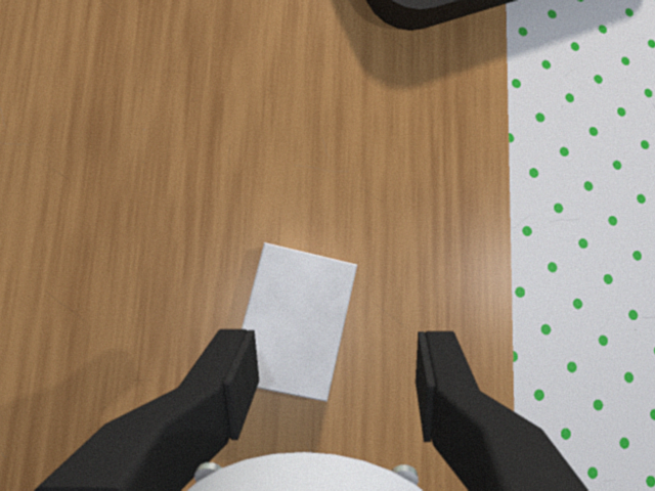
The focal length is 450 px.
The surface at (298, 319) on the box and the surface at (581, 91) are 260mm apart.
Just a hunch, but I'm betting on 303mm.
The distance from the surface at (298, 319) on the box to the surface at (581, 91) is 260mm.
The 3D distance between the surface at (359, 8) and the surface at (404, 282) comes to 189mm.
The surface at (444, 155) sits 298mm from the camera.
